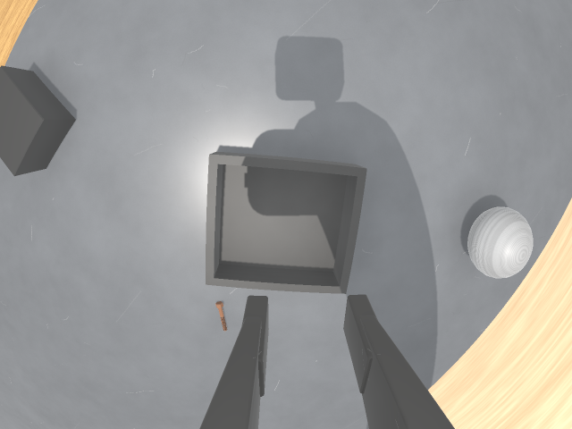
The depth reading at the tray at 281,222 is 10 inches.
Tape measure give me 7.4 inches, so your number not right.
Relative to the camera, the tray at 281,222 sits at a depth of 7.4 inches.
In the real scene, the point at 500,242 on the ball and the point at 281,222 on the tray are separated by 5.5 inches, point to point.
